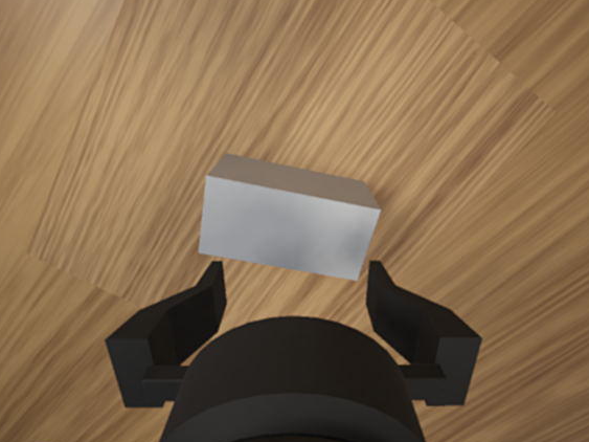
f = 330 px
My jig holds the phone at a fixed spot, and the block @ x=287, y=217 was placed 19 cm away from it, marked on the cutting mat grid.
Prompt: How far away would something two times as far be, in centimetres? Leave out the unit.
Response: 38

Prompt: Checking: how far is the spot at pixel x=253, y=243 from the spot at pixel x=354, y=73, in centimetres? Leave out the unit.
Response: 12.5

